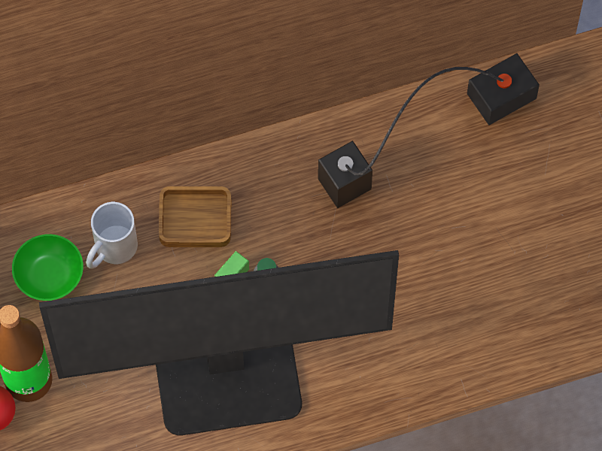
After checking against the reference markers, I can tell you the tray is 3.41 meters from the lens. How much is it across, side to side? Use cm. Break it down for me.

Depth = 341.0 cm (your figure)
Edge pixels: (159, 216), (230, 216)
Size in pixels = 230 - 159 = 71 px
Focal length ~ 2620 px
Actual size = depth * size in pixels / focal length = 341.0 * 71 / 2620 = 9.2 cm
